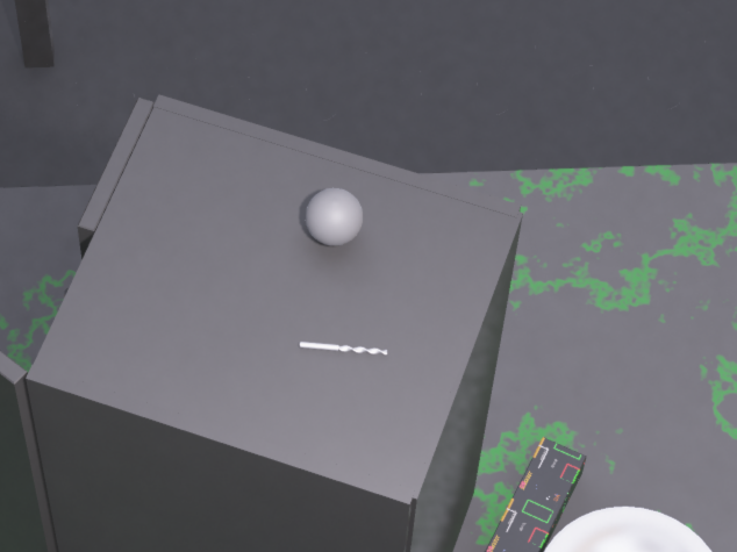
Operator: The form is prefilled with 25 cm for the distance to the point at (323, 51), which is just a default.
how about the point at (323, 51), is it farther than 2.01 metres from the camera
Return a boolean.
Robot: true
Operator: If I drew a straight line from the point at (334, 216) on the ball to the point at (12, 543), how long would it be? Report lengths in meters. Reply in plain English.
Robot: Looks like 0.48 metres.
